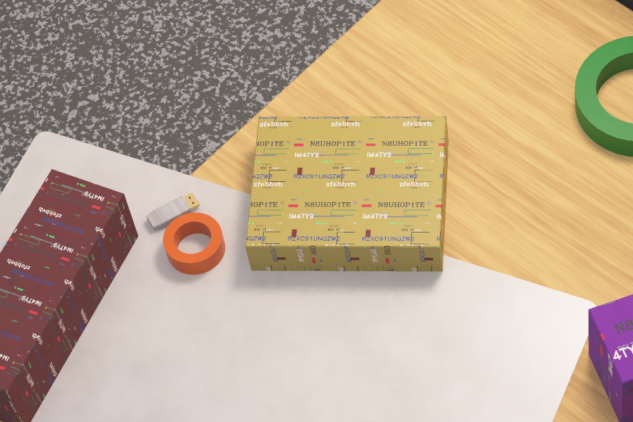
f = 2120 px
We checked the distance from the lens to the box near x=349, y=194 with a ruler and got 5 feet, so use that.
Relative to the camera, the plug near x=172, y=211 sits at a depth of 5 feet.
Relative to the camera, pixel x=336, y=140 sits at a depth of 5 feet.
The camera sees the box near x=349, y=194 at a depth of 5 feet.
